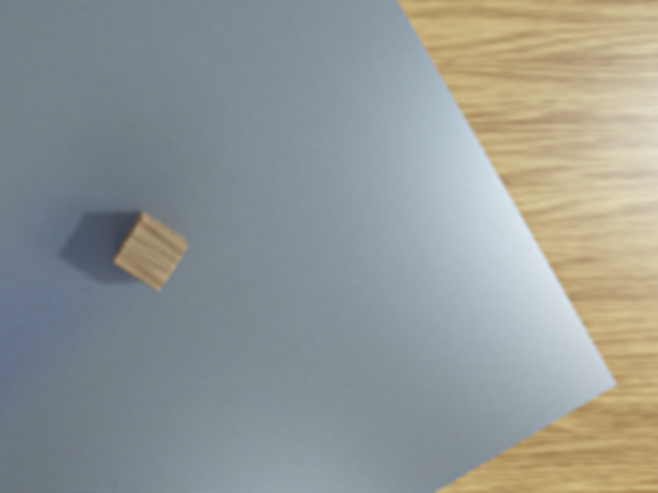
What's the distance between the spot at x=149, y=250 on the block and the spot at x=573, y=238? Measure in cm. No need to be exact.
around 25 cm
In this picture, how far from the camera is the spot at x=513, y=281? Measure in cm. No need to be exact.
around 48 cm
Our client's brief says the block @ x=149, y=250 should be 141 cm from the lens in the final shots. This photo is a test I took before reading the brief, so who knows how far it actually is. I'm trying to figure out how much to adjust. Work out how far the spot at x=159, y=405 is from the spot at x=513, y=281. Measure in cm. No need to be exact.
around 22 cm
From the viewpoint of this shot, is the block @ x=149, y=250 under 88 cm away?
yes
